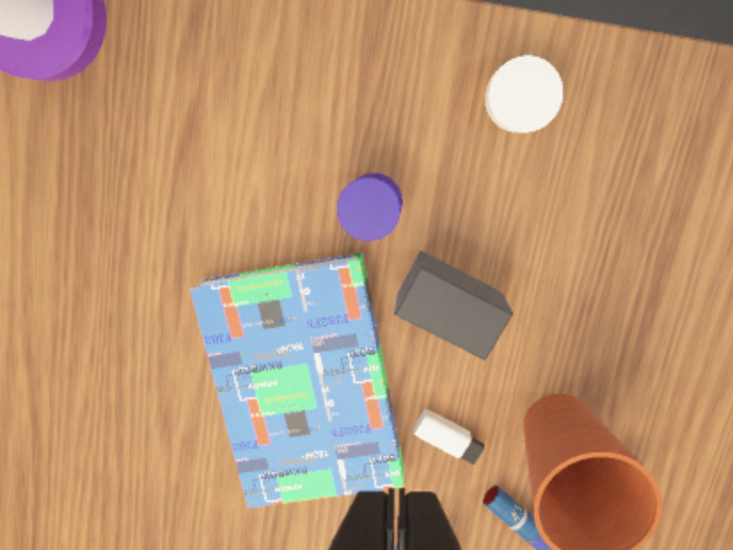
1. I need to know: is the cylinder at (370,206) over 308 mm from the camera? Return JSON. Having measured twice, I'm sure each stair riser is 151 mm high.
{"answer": true}
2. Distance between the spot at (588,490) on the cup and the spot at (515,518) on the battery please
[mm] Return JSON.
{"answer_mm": 69}
